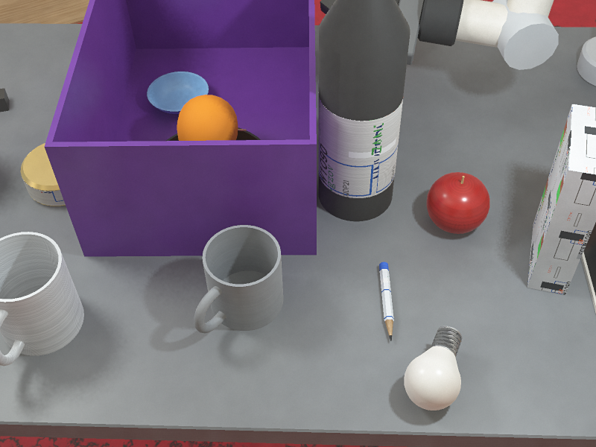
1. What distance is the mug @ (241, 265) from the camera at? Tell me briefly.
About 84.7 cm from the camera.
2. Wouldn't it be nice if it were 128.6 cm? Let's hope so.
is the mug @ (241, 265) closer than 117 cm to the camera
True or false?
True.
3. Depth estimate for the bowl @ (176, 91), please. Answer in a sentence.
The camera is 104.9 cm from the bowl @ (176, 91).
